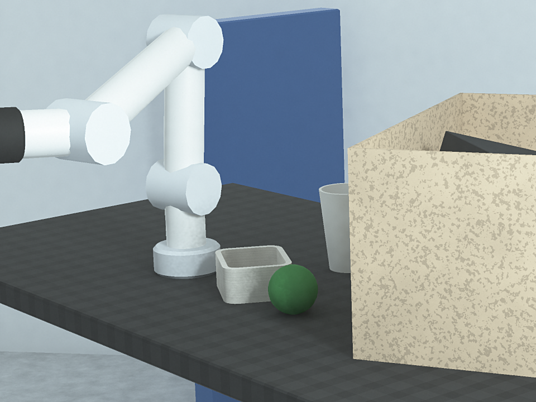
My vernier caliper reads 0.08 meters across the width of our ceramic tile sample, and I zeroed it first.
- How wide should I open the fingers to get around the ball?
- Probably around 0.06 meters.
